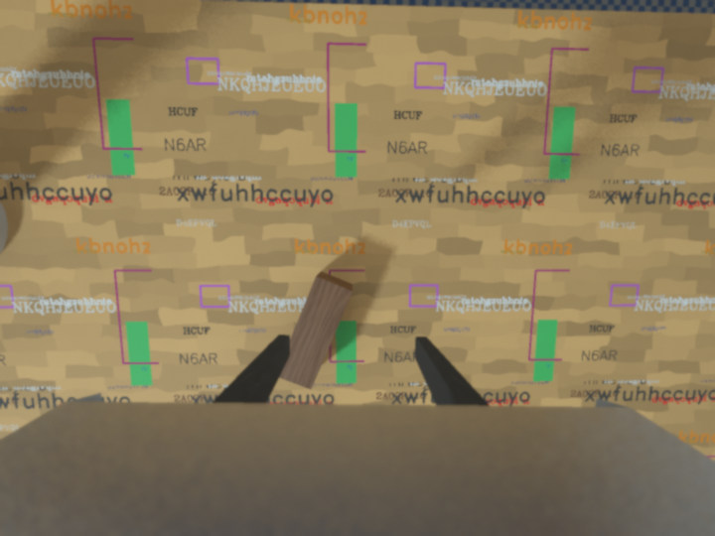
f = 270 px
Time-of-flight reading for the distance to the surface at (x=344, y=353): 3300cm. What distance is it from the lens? I think there's been a mix-up: it looks like 25.3cm, not 3300cm.
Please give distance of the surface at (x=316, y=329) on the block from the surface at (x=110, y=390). About 21.2cm.
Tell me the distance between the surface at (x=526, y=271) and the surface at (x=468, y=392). approx 20.7cm
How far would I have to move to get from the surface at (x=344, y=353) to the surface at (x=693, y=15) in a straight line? ~42.3cm
